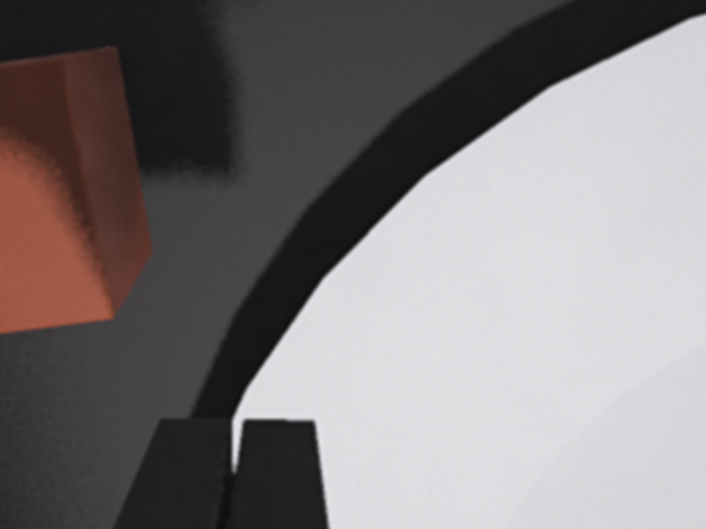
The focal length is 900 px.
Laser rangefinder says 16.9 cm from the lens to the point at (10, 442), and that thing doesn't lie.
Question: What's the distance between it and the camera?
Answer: 16.9 cm

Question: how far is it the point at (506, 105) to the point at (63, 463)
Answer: about 10.6 cm

